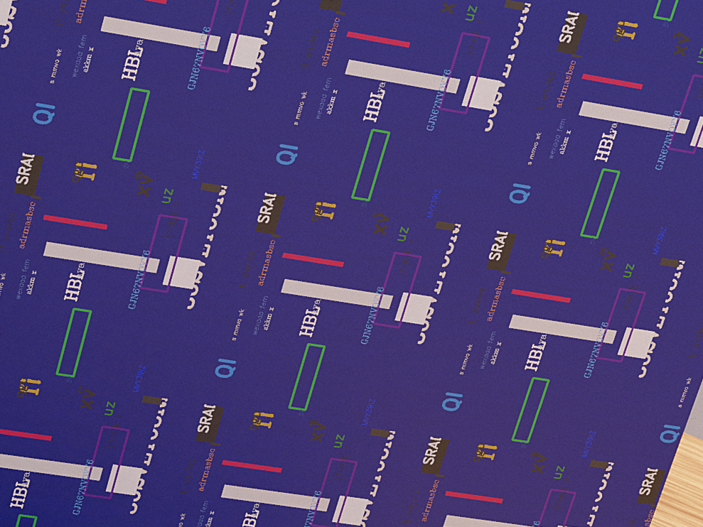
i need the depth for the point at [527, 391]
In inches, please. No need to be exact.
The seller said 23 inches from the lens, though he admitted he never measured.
29 inches
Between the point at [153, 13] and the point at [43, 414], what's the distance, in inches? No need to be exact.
4 inches
